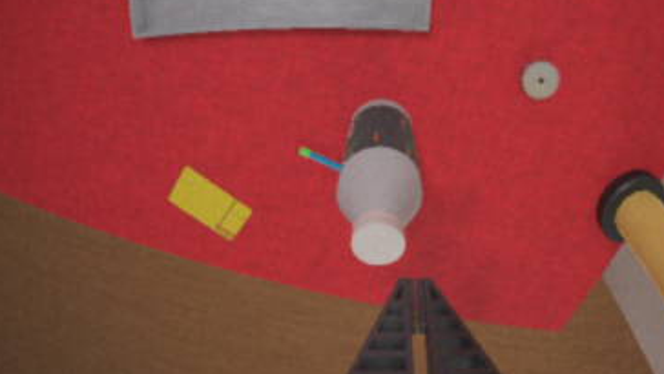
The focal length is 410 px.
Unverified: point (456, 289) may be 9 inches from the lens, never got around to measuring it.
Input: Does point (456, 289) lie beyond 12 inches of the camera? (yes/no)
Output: yes
